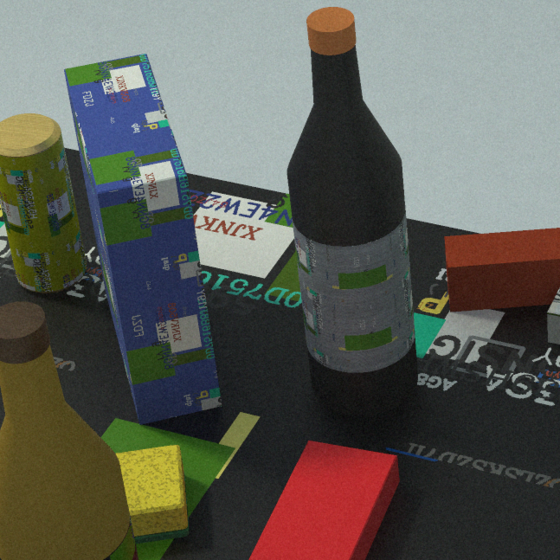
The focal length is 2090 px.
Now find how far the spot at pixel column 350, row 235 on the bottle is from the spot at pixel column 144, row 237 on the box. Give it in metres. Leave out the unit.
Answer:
0.14
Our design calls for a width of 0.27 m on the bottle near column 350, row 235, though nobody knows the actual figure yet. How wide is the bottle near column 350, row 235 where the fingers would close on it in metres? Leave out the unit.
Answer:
0.07
